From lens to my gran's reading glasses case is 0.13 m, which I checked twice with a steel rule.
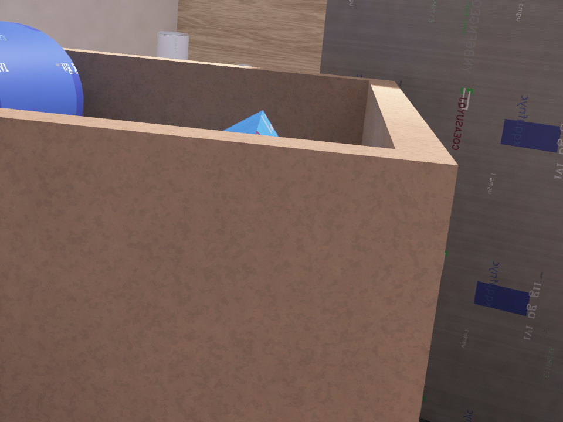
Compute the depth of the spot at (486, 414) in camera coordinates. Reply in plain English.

Close to 0.374 m.

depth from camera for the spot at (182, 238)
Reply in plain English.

It's roughly 0.16 m from the lens.

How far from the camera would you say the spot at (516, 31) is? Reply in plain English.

Its depth is about 0.333 m.

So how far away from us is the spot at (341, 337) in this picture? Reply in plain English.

About 0.162 m from the camera.

